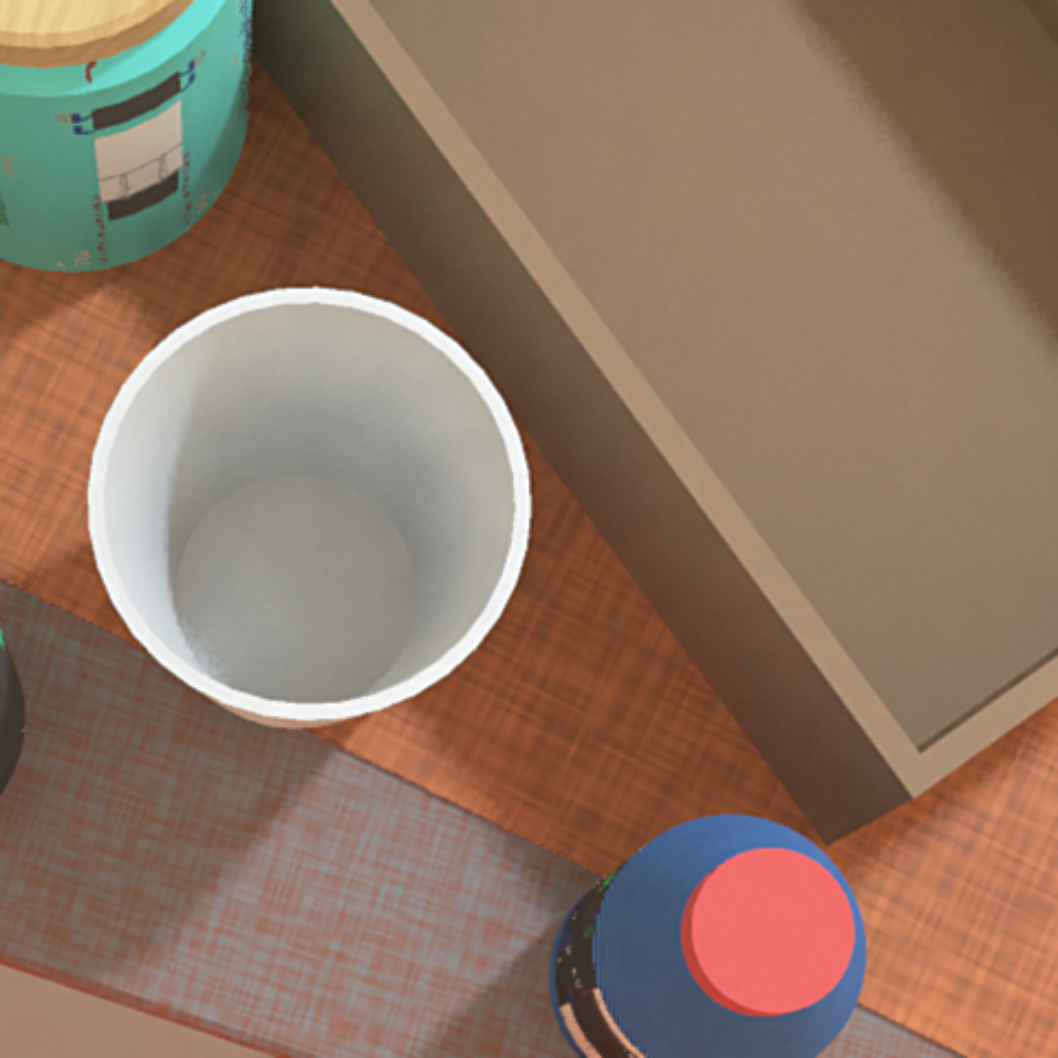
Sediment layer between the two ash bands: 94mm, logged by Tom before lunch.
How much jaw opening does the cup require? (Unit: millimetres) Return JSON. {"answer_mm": 88}
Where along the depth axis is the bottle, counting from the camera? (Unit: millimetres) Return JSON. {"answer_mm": 559}
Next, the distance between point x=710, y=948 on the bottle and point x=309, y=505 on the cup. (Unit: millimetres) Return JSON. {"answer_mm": 189}
